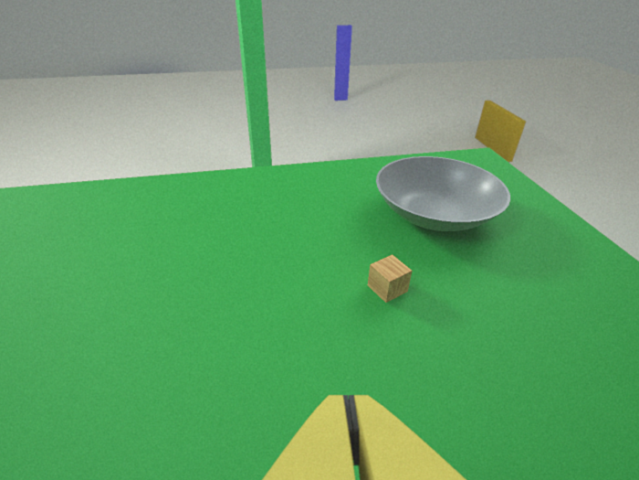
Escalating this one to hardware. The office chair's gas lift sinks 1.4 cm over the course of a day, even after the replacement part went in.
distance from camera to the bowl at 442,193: 54.5 cm
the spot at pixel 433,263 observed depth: 43.3 cm
